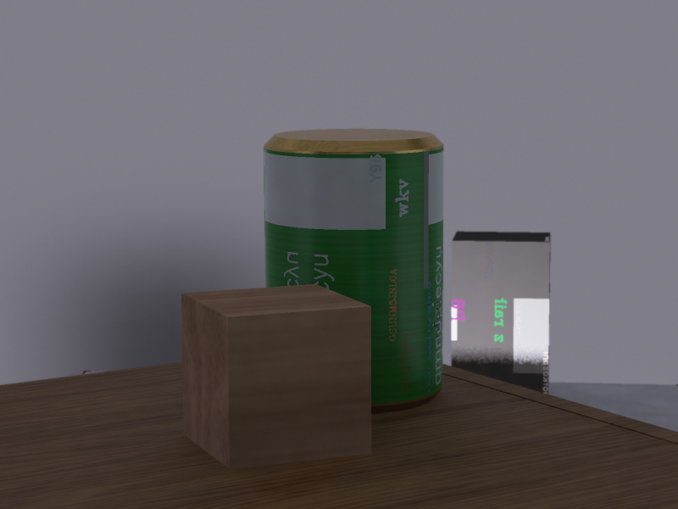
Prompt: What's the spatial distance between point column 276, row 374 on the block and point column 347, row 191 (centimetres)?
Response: Straight line: 9.6 cm.

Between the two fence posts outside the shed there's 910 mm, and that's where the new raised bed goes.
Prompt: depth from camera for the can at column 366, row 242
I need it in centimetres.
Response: That's 69.8 cm.

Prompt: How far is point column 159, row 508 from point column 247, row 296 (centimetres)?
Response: That's roughly 11 cm.

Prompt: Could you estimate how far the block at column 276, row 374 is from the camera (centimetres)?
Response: That's 63.2 cm.

